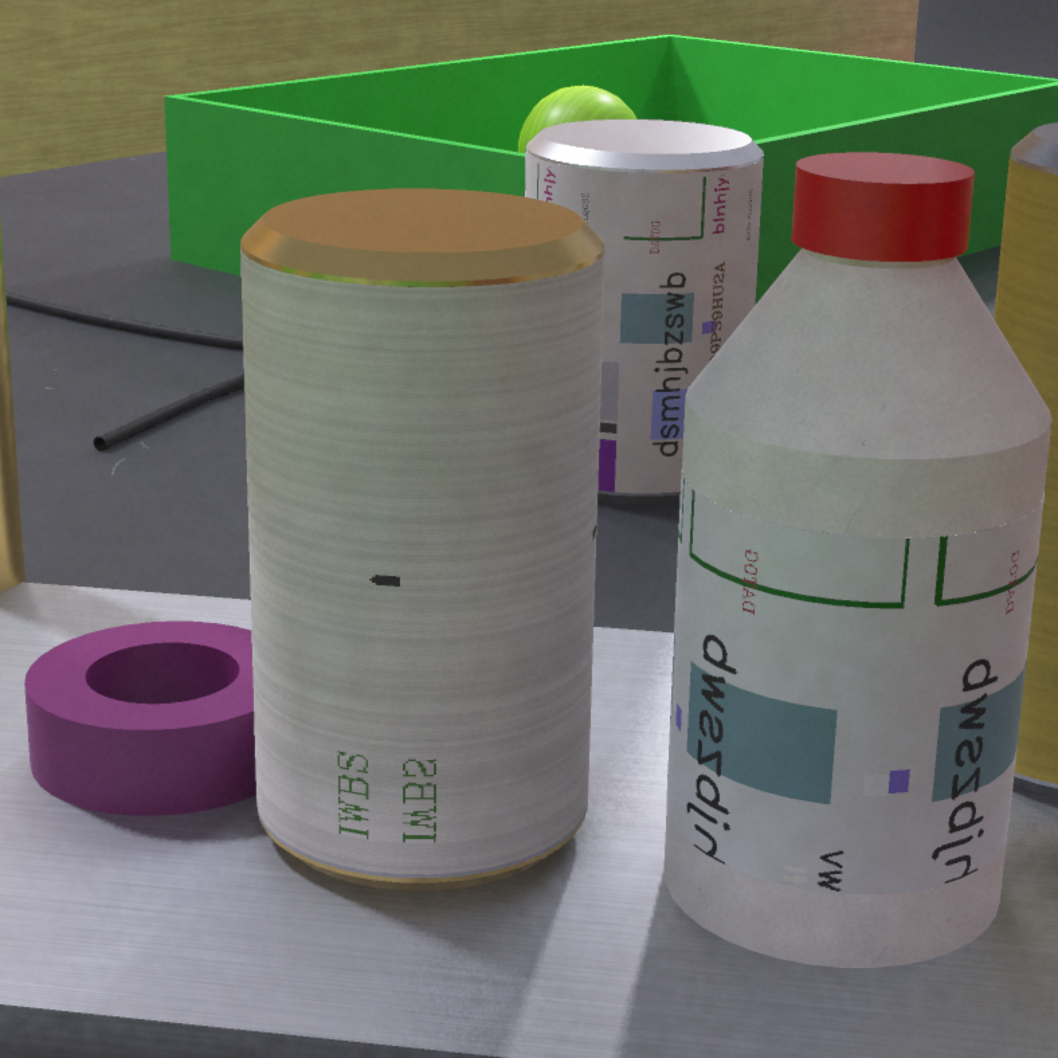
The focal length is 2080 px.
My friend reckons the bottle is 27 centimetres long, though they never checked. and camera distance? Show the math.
True size ≈ 14.3 cm
Endpoints: (813, 964), (894, 154)
Size in pixels = √((894 − 813)² + (964 − 154)²) = 814 px
Distance = focal length × true size ÷ size in pixels = 2080 × 14.3 ÷ 814 = 36.5 cm
